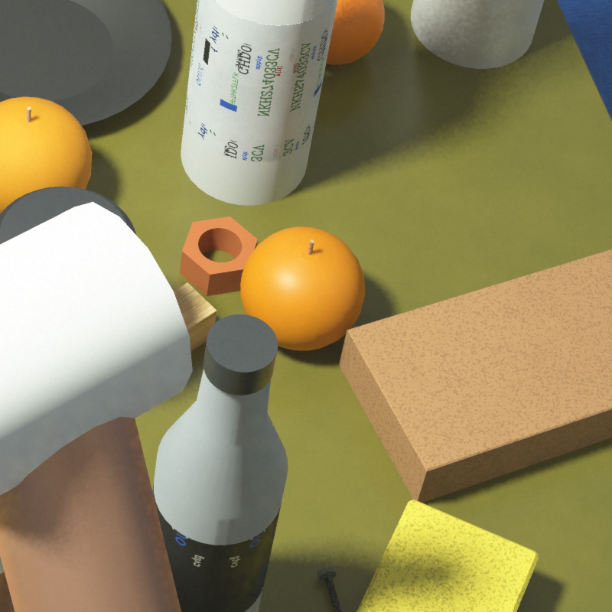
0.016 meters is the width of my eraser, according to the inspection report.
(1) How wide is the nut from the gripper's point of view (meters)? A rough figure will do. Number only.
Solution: 0.04
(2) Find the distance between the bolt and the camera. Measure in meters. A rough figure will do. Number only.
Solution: 1.05
